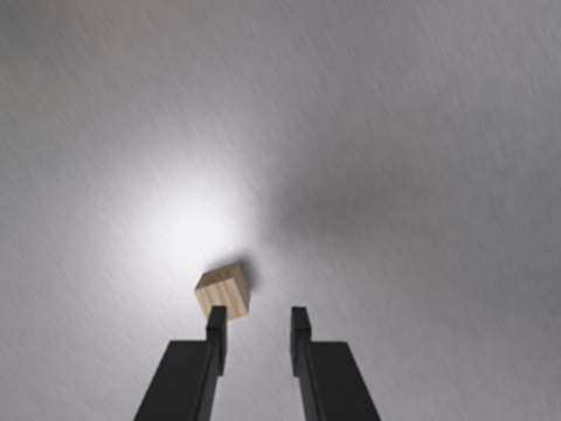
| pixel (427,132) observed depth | 196 mm |
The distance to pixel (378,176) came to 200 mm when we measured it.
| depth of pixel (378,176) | 200 mm |
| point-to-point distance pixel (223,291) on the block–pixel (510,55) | 212 mm |
